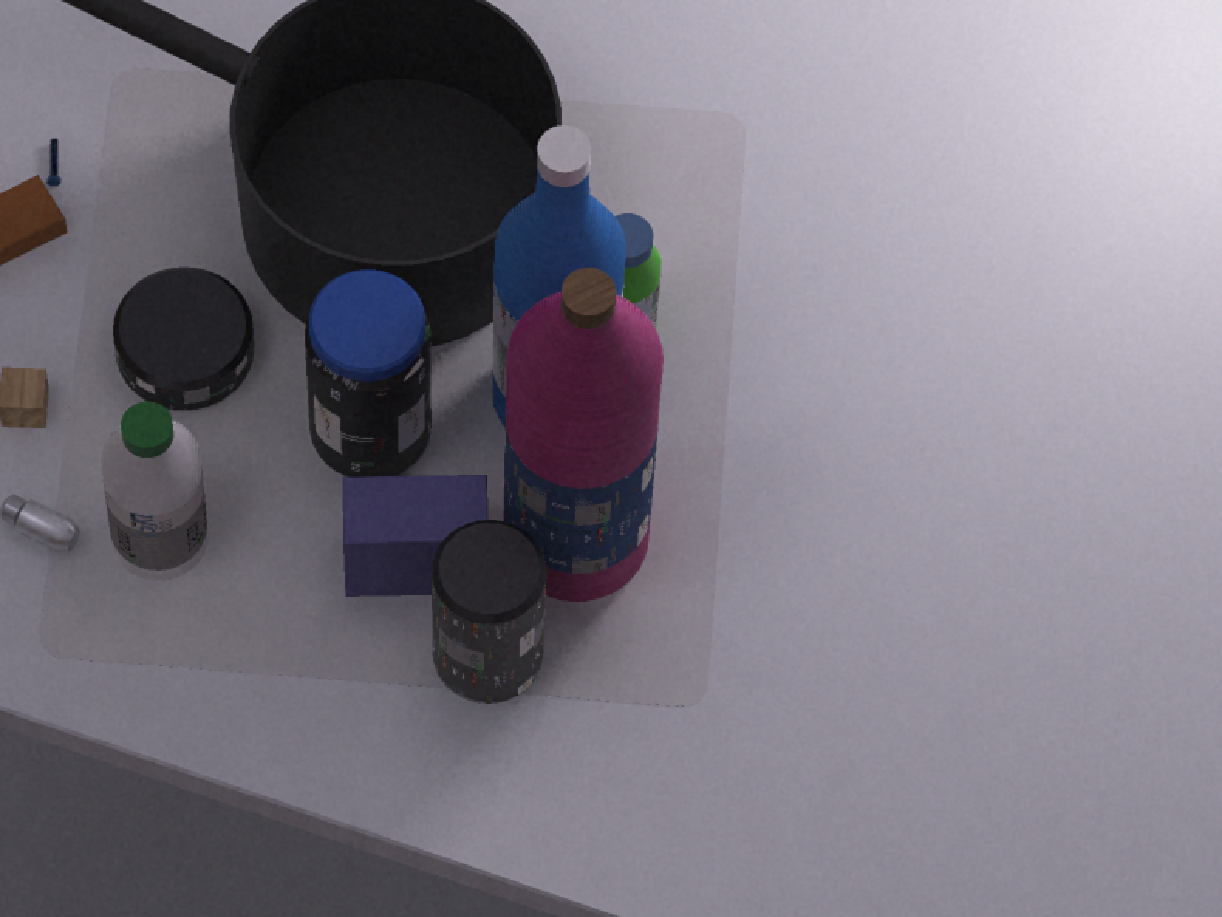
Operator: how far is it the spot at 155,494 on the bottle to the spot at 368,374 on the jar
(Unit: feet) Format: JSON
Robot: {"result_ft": 0.5}
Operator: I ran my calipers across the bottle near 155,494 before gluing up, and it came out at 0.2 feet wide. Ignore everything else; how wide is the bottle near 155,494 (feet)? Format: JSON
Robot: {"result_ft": 0.2}
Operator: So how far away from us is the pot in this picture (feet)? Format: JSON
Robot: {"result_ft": 11.3}
